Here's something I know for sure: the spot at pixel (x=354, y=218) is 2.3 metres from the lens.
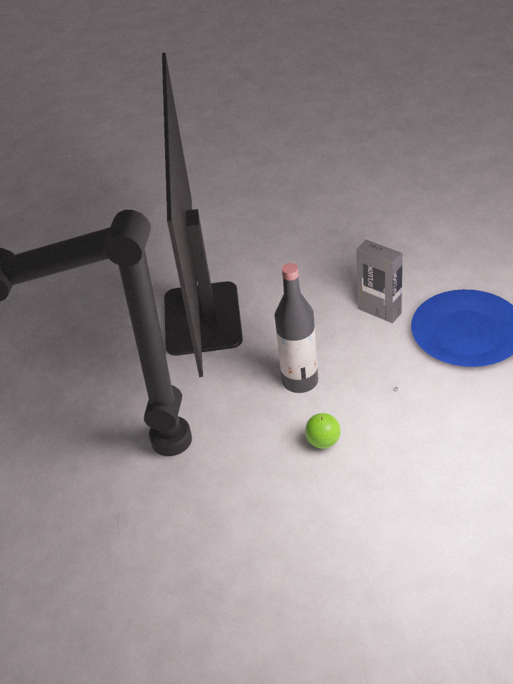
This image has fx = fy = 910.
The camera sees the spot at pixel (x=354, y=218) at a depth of 2.3 metres.
